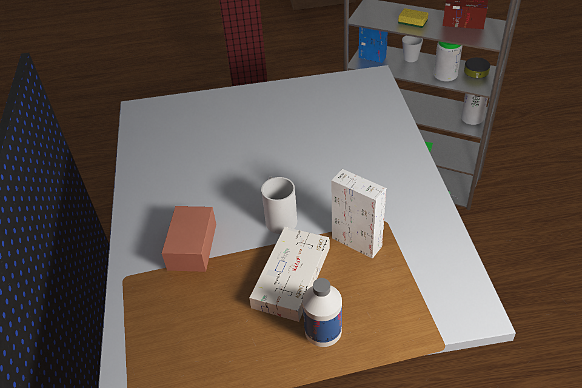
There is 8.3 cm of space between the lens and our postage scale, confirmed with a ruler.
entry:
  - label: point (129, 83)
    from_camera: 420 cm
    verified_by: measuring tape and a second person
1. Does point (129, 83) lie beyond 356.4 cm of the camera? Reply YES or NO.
YES
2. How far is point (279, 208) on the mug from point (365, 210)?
It comes to 25.6 cm.
